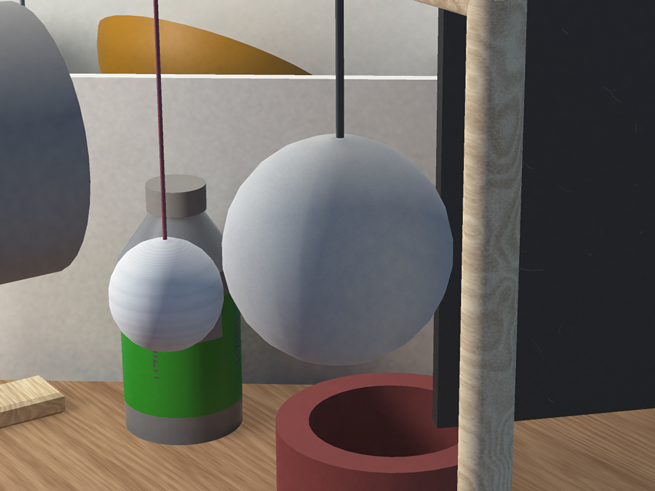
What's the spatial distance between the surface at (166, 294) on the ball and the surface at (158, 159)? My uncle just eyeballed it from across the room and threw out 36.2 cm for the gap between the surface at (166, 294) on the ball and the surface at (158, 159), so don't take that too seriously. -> Around 33.9 cm, point to point.
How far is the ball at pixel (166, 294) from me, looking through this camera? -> That's 60.7 cm.
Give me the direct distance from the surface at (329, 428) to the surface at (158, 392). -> It comes to 9.9 cm.
